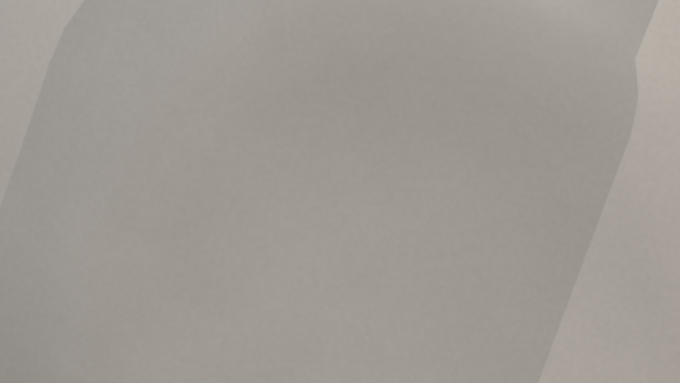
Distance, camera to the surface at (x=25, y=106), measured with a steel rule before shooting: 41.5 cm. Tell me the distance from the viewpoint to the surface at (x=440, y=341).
It's 42 cm away.
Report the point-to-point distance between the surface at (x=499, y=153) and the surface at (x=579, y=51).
I get 1.8 cm.
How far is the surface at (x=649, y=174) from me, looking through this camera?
42.5 cm.
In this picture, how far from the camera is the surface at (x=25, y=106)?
From what you told me, 41.5 cm.
